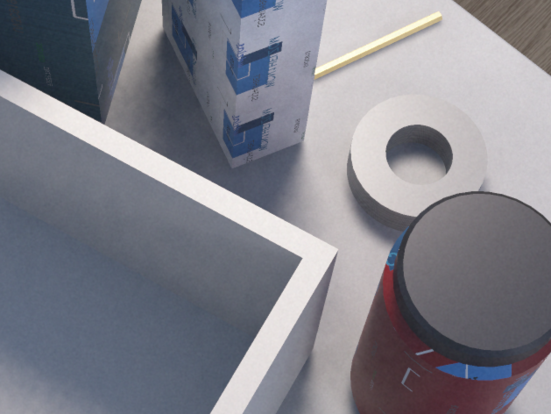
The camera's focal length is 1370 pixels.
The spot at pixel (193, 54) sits 0.652 meters from the camera.
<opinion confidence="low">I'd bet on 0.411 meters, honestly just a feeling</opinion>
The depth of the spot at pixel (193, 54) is 0.652 meters.
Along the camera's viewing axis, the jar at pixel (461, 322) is 0.49 meters out.
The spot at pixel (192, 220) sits 0.547 meters from the camera.
